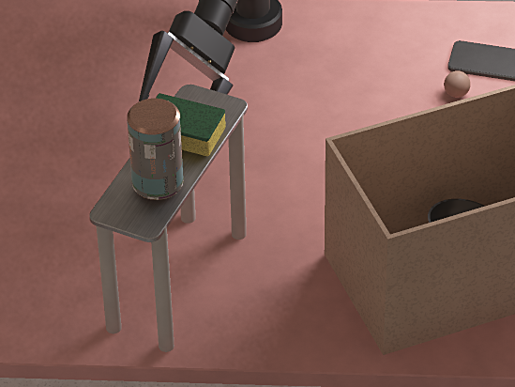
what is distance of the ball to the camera 3.1 meters
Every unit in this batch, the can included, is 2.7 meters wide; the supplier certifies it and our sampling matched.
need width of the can Roughly 0.06 meters. The 2.7 meters figure must have the wrong number or unit.
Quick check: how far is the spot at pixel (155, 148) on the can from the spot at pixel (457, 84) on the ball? 0.68 meters
